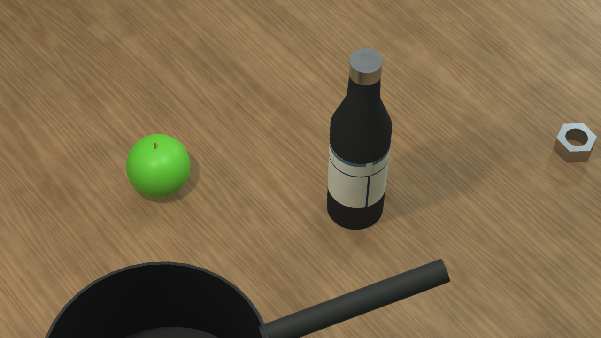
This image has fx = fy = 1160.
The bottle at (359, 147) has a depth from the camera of 110.4 centimeters.
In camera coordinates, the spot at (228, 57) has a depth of 135.9 centimeters.
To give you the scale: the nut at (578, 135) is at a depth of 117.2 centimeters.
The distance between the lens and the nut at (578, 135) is 117.2 centimeters.
